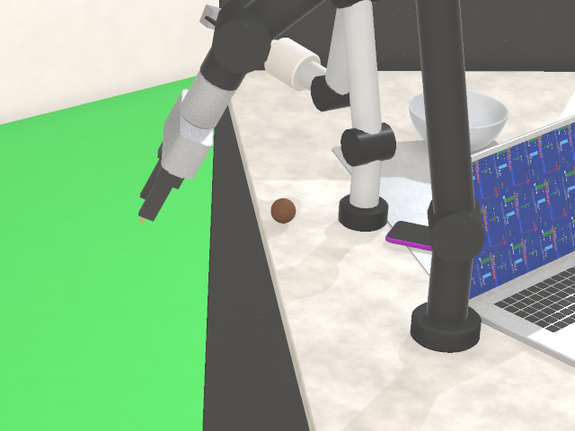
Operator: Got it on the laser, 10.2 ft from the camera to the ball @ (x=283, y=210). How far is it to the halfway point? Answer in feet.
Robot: Going by the figure you gave, it's 5.1 ft.
